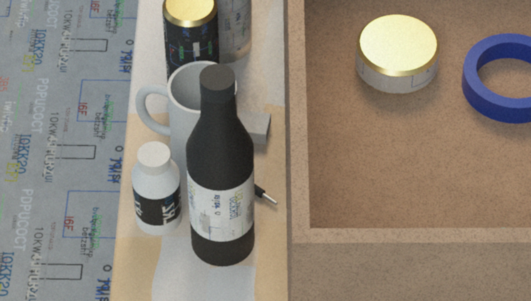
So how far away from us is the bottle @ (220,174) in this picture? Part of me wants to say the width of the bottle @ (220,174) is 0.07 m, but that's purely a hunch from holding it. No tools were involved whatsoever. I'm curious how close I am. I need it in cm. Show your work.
Actual size ≈ 5.9 cm
Edges: (187, 165), (254, 164)
Size in the image = √((254 - 187)² + (165 - 164)²) = 67 px
Focal length ≈ 1600 px
Distance from the camera = focal length × actual size / size in the image = 1600 × 5.9 / 67 = 140.9 cm
